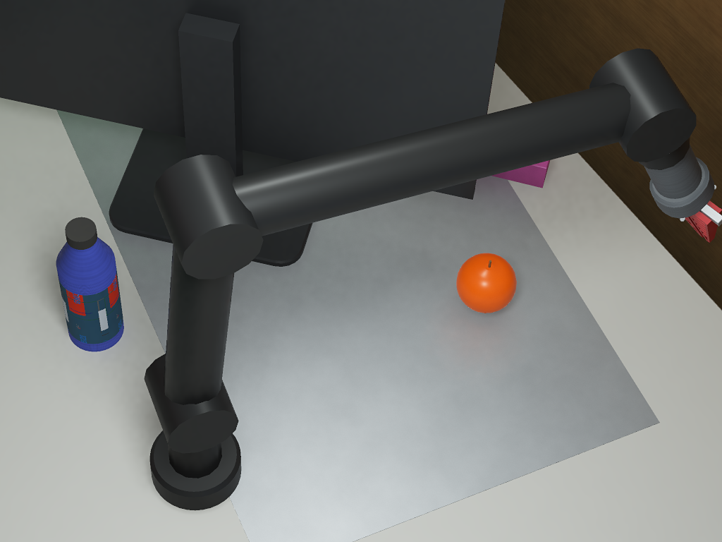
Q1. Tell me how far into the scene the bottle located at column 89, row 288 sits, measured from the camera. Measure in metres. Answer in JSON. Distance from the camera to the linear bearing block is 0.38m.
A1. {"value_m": 1.63}

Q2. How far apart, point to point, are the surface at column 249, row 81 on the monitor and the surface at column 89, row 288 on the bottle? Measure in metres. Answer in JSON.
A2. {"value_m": 0.27}

